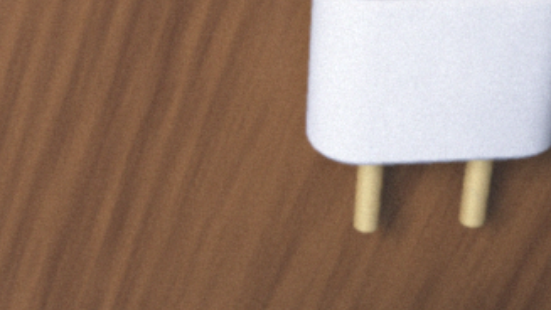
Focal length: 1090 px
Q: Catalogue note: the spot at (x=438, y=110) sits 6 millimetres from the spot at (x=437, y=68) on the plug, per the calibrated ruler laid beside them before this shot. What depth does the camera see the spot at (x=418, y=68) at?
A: 138 millimetres
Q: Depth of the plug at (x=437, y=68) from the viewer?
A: 138 millimetres
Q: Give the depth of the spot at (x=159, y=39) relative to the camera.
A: 147 millimetres
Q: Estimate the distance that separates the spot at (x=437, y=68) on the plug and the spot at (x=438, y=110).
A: 6 millimetres
